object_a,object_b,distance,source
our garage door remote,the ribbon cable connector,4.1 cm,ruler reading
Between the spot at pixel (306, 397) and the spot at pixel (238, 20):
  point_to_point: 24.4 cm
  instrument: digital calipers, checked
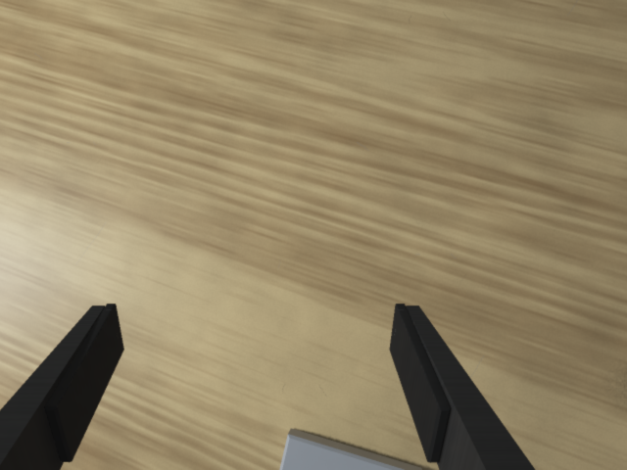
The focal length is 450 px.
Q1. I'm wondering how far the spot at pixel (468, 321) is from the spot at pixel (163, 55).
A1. Straight line: 25.6 cm.

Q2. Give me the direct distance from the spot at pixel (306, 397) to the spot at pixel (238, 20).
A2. 24.4 cm

